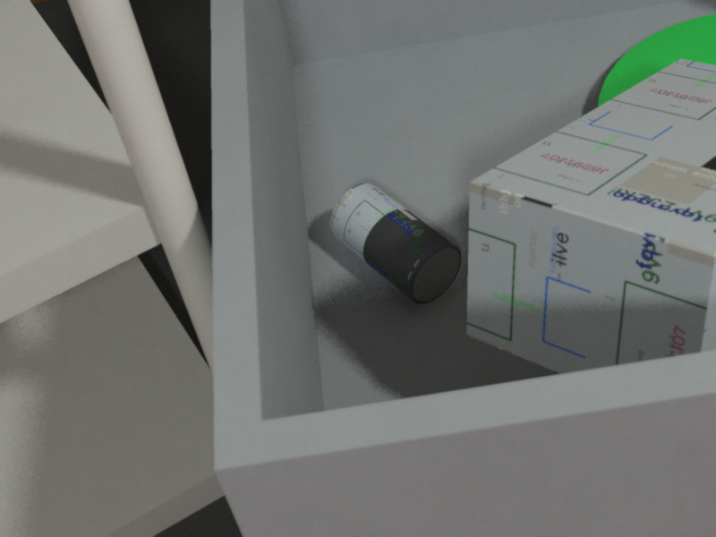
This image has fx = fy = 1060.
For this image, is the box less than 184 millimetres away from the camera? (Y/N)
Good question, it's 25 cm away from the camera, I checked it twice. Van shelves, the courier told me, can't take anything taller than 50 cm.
N
